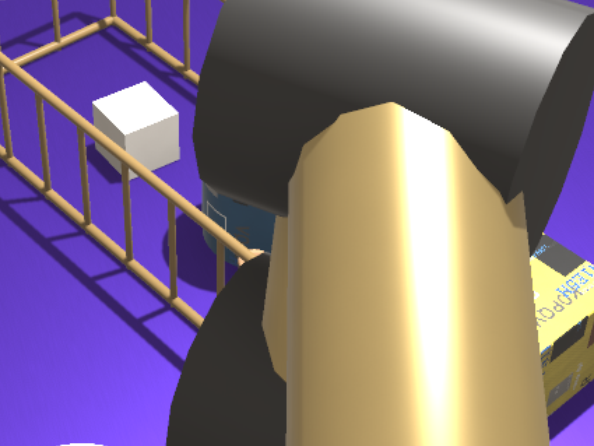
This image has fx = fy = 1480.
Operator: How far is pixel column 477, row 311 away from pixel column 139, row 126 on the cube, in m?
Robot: 0.599 meters
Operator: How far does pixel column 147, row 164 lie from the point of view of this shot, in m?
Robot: 1.044 meters
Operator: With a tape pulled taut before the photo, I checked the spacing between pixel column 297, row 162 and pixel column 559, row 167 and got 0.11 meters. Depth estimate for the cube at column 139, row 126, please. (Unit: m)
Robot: 1.032 meters
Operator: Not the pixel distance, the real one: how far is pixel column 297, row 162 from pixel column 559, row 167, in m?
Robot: 0.11 meters
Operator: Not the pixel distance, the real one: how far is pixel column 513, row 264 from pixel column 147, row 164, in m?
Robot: 0.607 meters
